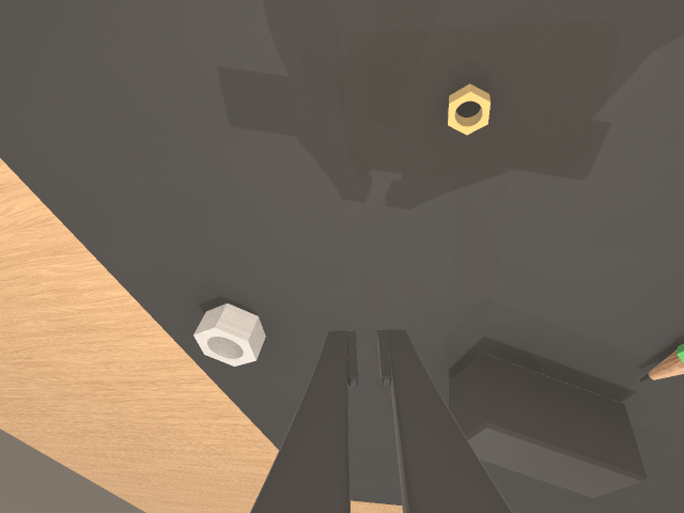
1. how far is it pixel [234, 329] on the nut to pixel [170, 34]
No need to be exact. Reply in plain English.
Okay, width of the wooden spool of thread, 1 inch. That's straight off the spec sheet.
Looks like 4 inches.
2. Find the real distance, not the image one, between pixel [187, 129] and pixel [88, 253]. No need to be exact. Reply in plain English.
That's roughly 74 inches.
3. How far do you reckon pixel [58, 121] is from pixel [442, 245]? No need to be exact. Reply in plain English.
It's about 5 inches.
